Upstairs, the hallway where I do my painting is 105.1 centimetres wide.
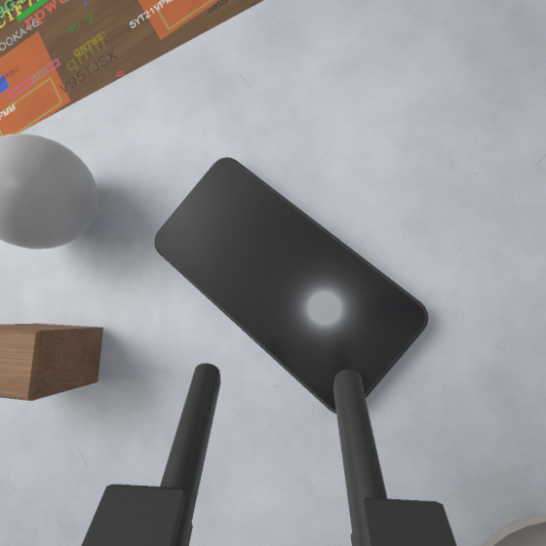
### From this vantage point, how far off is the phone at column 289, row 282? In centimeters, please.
19.2 cm

